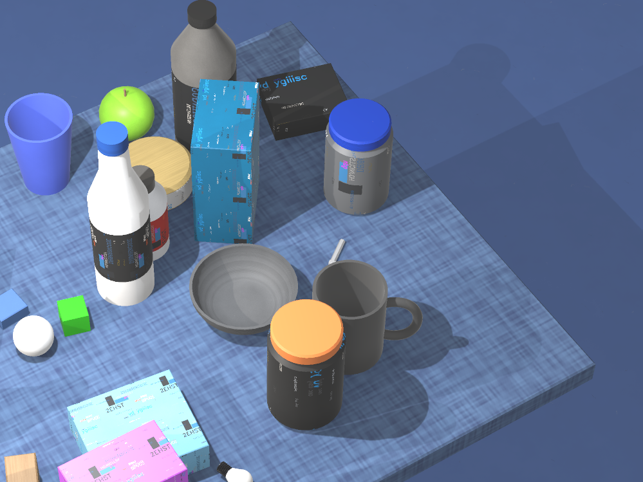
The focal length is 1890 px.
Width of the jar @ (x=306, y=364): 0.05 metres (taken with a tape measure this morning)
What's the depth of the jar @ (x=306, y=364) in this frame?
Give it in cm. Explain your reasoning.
Real size ≈ 5.0 cm (given)
Edge pixels: (267, 364), (344, 364)
Size in pixels = 344 - 267 = 77 px
Distance from the camera = focal length · real size / size in pixels = 1890 · 5.0 / 77 = 122.7 cm
